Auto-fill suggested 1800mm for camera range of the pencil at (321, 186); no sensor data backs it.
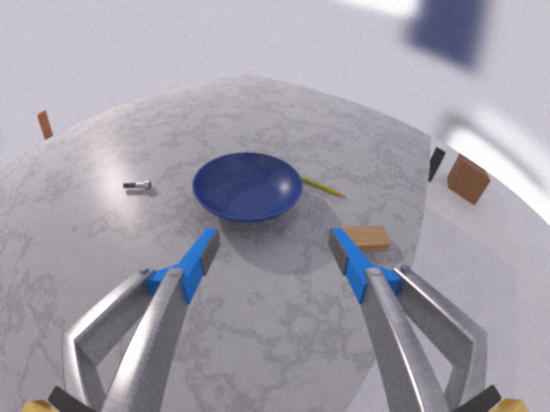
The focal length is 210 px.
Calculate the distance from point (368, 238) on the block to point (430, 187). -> 2172mm
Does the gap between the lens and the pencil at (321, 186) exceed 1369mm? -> nope
